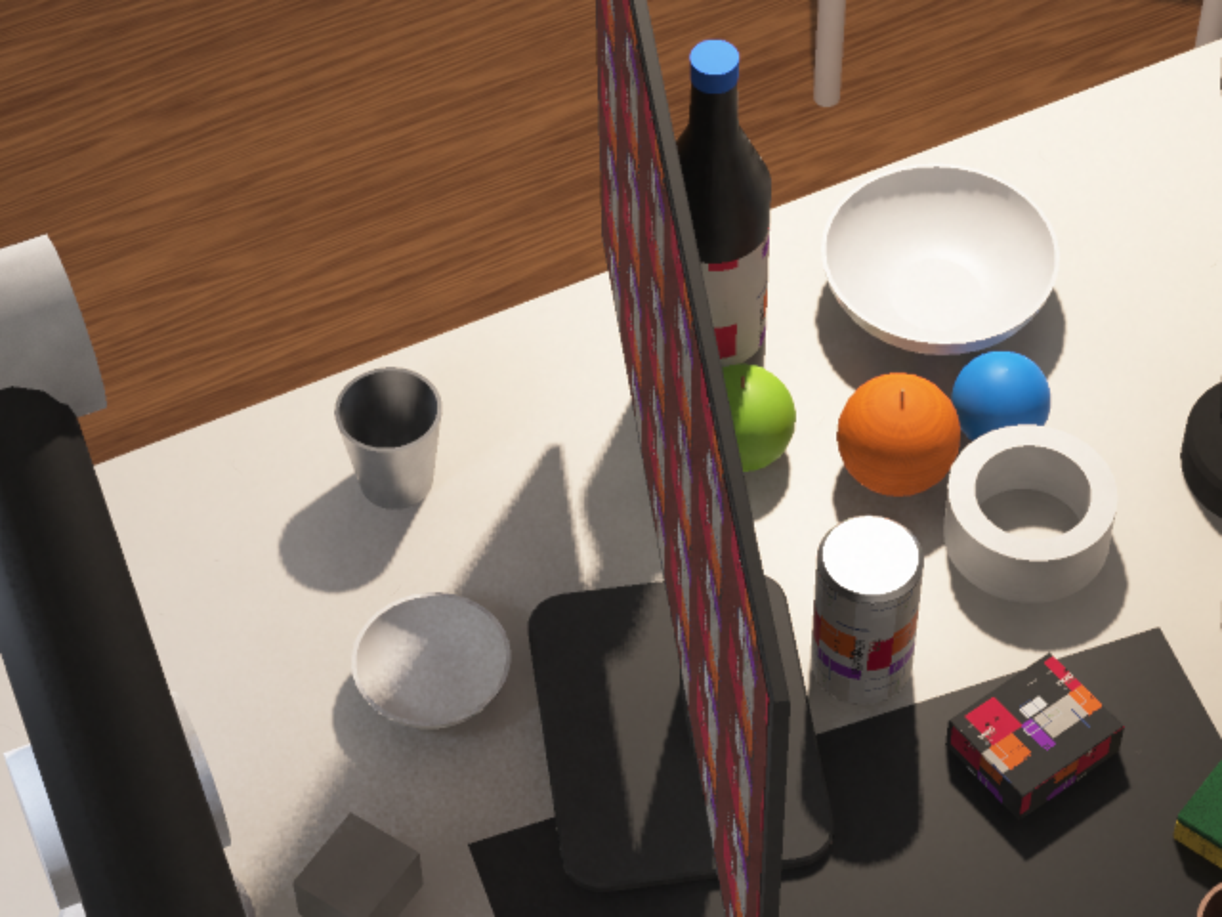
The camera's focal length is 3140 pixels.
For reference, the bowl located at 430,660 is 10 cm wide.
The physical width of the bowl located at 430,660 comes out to 10 cm.
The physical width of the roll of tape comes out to 11 cm.
